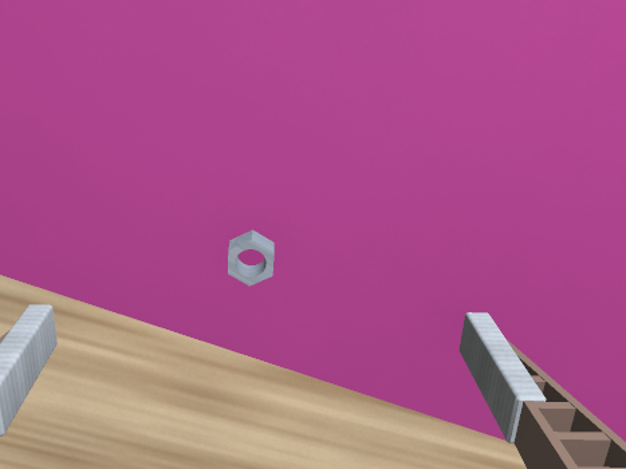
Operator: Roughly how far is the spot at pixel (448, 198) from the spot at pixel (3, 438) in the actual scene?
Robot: ~0.124 metres.
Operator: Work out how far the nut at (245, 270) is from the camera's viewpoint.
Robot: ~0.124 metres.
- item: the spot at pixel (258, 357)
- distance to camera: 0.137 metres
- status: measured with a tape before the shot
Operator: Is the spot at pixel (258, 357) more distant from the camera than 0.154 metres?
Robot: No.
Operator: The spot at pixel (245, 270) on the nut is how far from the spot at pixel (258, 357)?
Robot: ~0.025 metres.
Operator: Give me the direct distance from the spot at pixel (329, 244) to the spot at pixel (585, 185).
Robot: ~0.055 metres.
